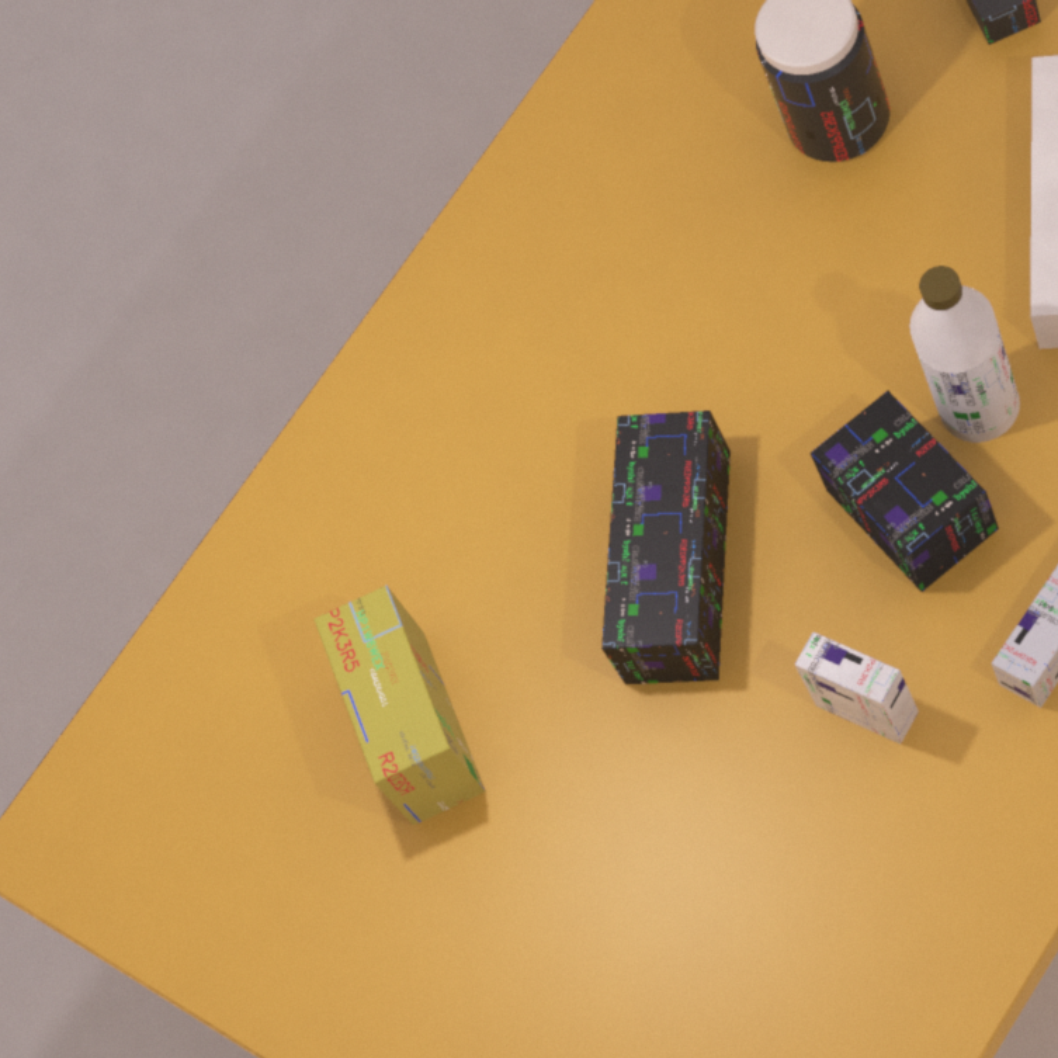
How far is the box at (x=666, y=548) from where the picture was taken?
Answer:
About 2.36 metres from the camera.
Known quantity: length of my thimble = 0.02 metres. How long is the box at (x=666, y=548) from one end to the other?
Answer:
around 0.21 metres
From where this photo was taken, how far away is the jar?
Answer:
2.45 metres.
